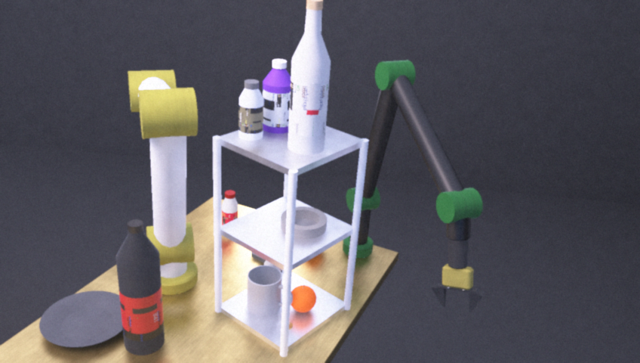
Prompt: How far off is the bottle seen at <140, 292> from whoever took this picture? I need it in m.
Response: Maybe 1.26 m.

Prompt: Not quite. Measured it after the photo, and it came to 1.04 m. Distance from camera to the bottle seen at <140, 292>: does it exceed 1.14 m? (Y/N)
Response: N

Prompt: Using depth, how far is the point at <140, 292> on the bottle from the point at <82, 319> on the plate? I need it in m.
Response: Straight line: 0.22 m.

